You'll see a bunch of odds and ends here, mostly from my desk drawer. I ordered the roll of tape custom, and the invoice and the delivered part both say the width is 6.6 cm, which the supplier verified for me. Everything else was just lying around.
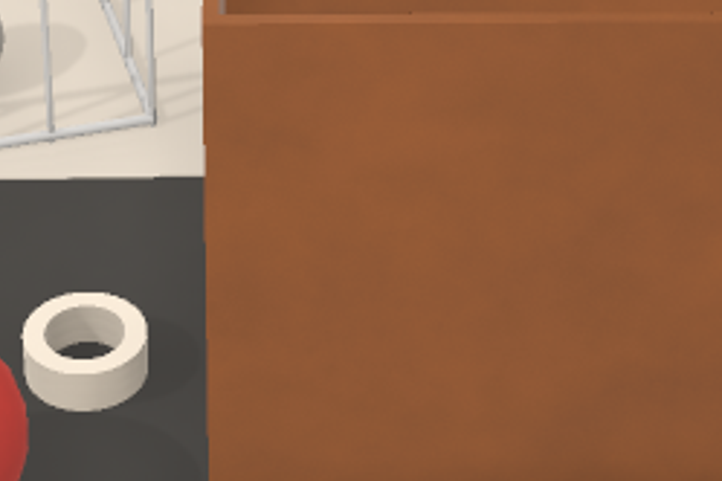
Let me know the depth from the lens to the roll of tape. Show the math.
Real size ~ 6.6 cm (your figure)
Edge pixels: (24, 352), (146, 352)
Size in pixels = 146 - 24 = 122 px
Focal length ~ 2280 px
Distance from the camera = focal length * real size / size in pixels = 2280 * 6.6 / 122 = 123.3 cm
